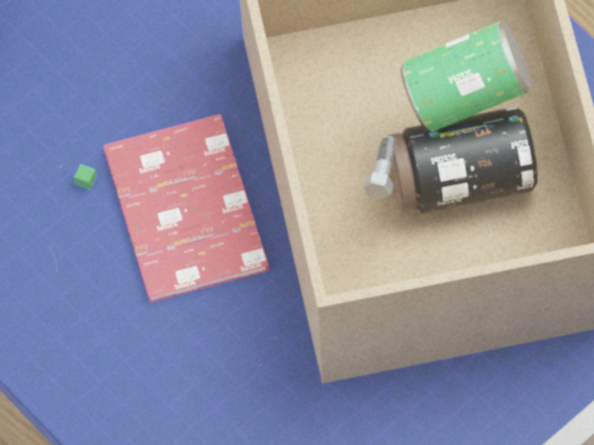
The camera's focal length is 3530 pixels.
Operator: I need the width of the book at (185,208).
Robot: 0.12 m
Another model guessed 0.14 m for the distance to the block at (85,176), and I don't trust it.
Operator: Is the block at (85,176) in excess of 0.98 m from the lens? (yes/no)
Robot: yes
